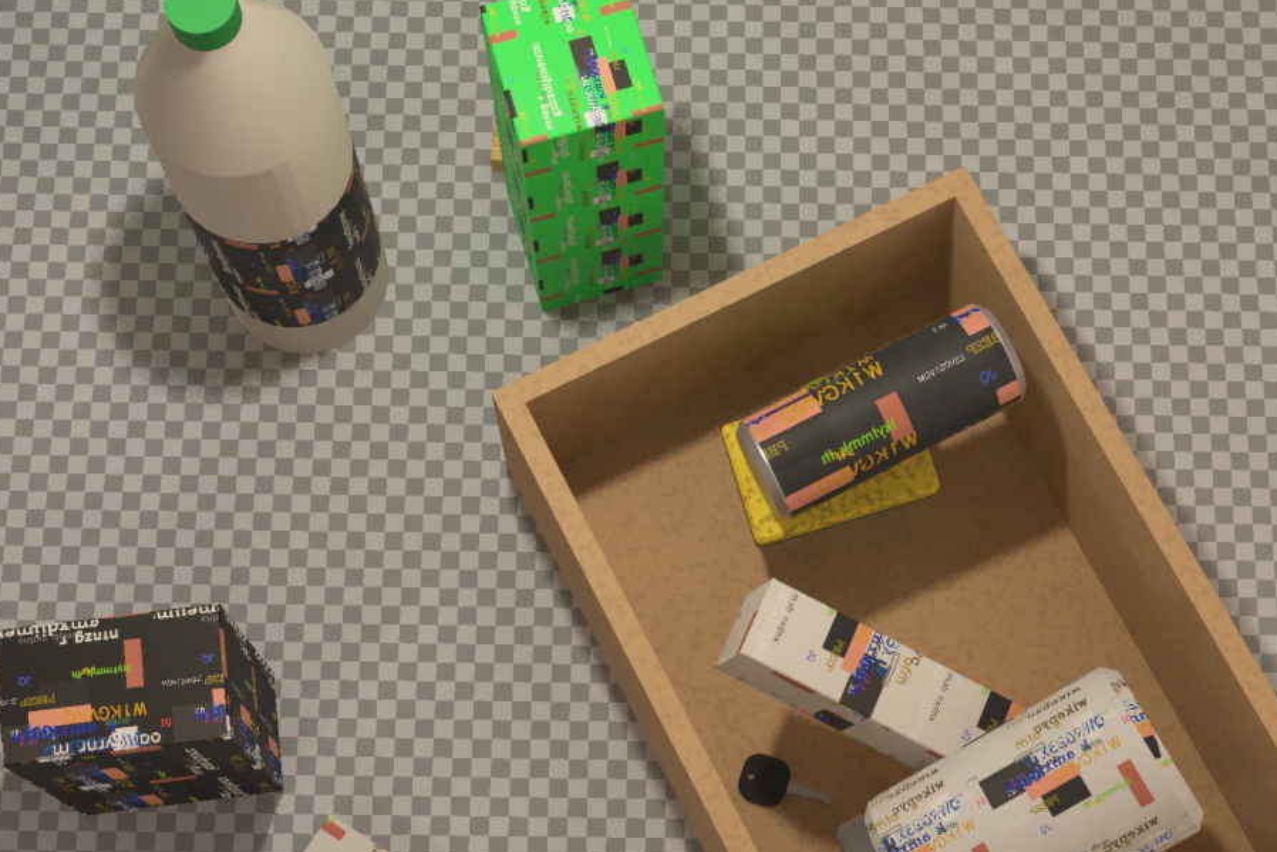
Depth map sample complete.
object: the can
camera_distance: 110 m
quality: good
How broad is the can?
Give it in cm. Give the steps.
110 m can't be right, so I'll go by the picture.
Depth ≈ 110.3 cm
Edge pixels: (857, 361), (907, 459)
Apparent size = sqrt((907 - 857)^2 + (459 - 361)^2) = 110 px
Focal length ≈ 2320 px
Physical size = depth * apparent size / focal length = 110.3 * 110 / 2320 = 5.2 cm
